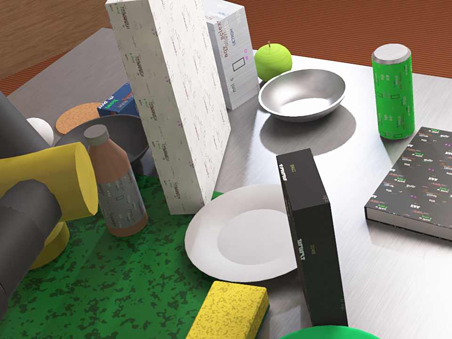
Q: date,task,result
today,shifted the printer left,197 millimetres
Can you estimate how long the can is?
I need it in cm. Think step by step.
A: Distance: about 106.7 cm
Edge pixels: (390, 43), (397, 140)
Size in the image = sqrt((397 - 390)^2 + (140 - 43)^2) = 97 px
Focal length: about 750 px
Real size = distance * size in the image / focal length = 106.7 * 97 / 750 = 13.8 cm
